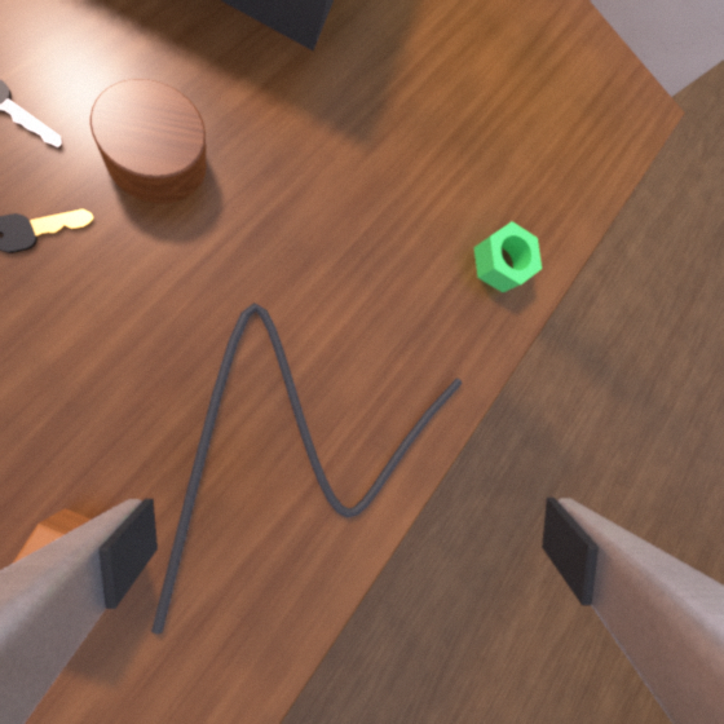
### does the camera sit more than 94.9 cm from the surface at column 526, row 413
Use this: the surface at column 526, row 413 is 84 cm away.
no

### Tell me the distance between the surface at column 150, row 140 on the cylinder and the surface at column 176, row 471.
approx. 13.5 cm

